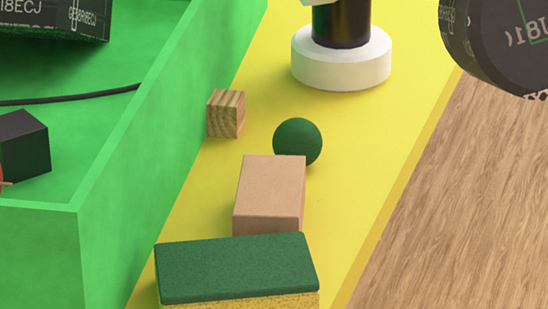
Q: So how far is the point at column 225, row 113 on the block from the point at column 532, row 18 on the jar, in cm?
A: approximately 40.5cm
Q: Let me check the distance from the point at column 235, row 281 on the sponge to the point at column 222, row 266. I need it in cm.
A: approximately 2cm
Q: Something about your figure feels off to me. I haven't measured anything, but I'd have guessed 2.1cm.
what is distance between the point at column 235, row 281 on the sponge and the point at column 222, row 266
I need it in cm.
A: approximately 2cm
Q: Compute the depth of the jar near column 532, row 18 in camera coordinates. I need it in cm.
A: approximately 75.8cm
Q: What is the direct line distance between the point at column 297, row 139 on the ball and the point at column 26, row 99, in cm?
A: approximately 25.9cm
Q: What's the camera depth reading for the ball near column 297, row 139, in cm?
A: approximately 106cm
